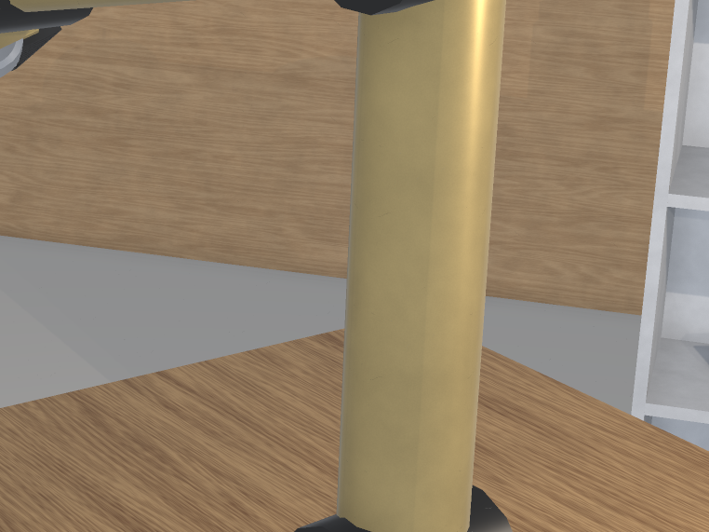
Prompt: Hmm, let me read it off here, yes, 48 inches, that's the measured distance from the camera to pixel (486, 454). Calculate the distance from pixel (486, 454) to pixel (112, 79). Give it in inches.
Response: 78.7 inches

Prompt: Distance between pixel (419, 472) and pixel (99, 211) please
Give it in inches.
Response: I get 95.5 inches.

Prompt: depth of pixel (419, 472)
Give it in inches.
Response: The camera is 32 inches from pixel (419, 472).

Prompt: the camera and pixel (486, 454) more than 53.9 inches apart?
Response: no

